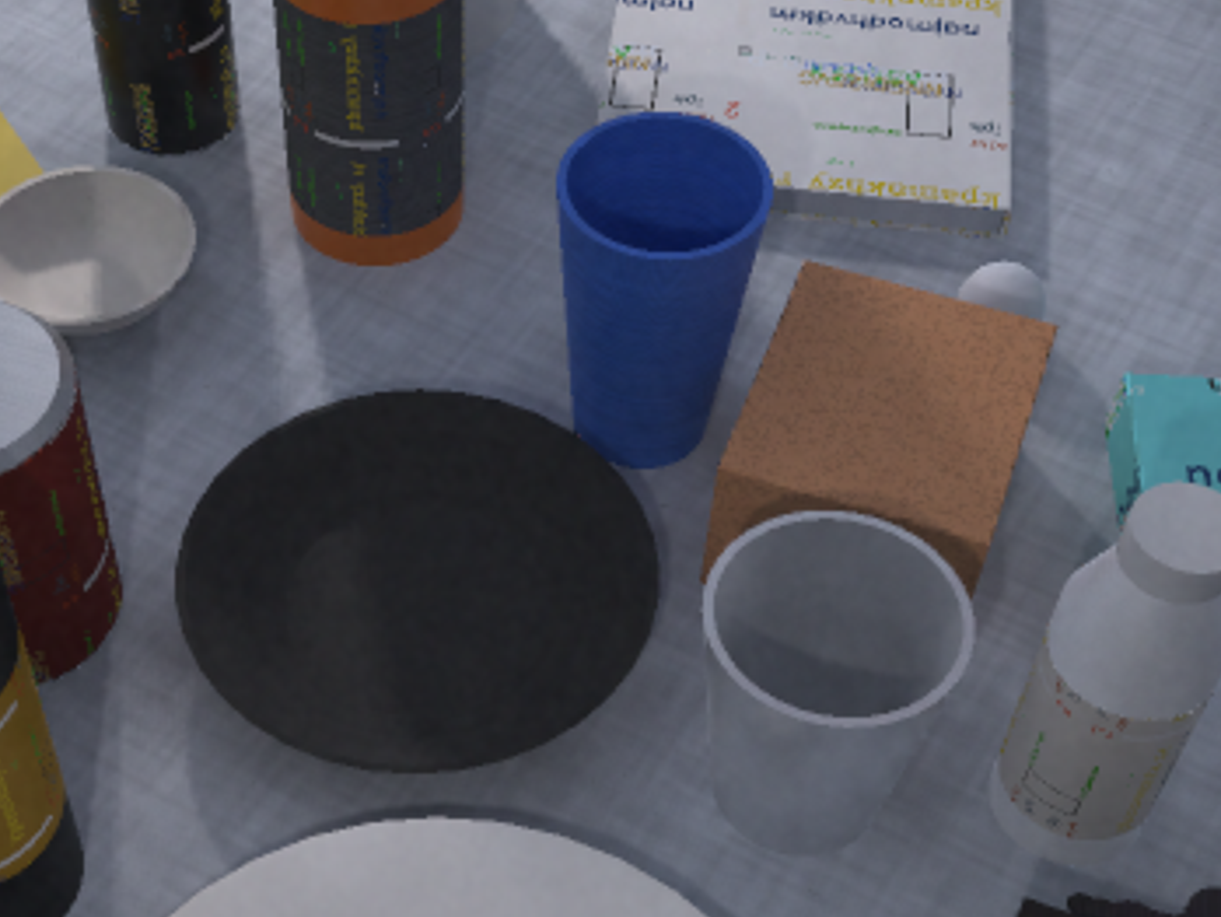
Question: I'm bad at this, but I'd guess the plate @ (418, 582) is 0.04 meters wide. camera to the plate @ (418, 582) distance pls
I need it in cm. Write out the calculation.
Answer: Actual span ~ 15.3 cm
Edges: (176, 581), (655, 581)
Apparent span = 655 - 176 = 479 px
Focal length ~ 2090 px
Distance from the camera = focal length * actual span / apparent span = 2090 * 15.3 / 479 = 66.8 cm
